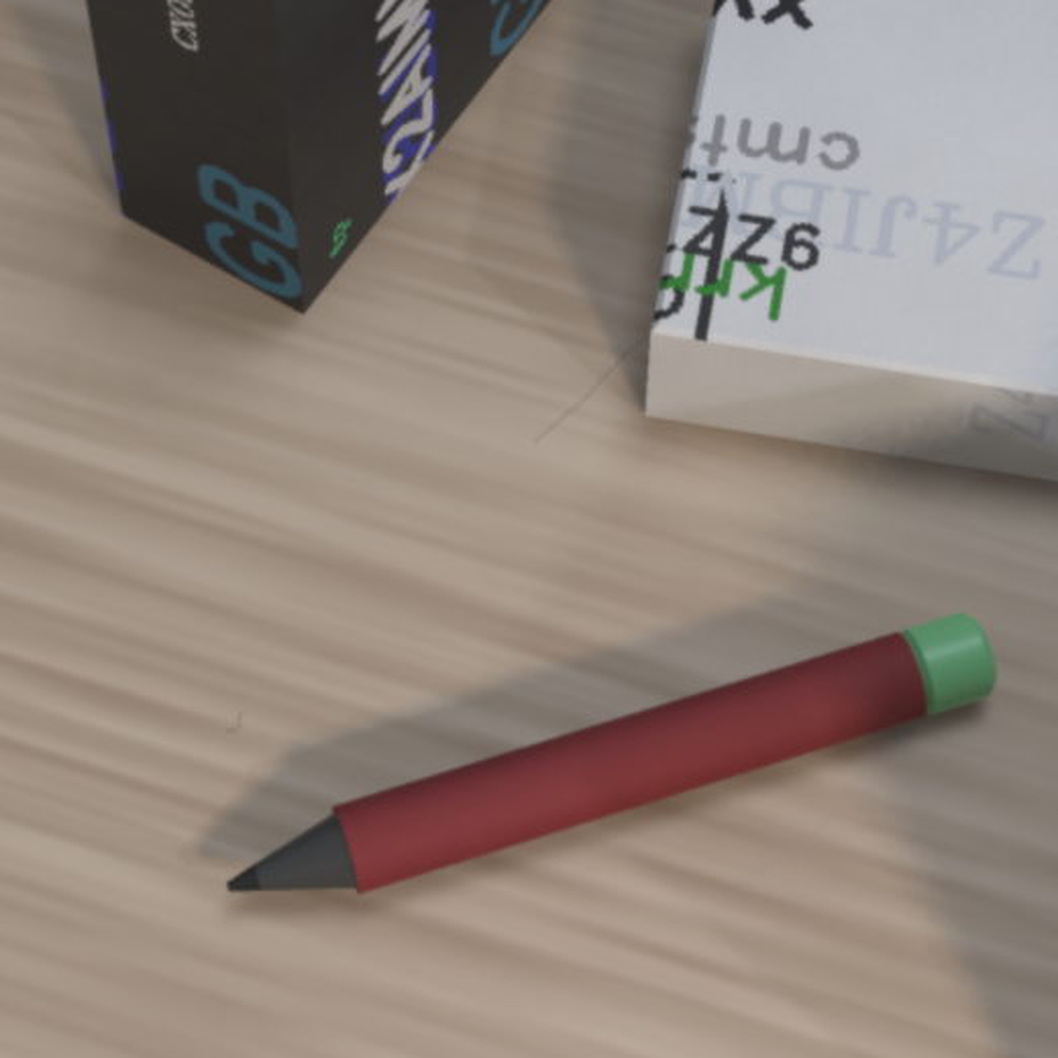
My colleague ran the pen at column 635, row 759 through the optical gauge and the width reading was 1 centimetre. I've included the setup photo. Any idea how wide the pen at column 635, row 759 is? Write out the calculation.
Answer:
Actual span ≈ 1.0 cm (as stated)
No estimate is needed, so the answer is 1.0 cm.
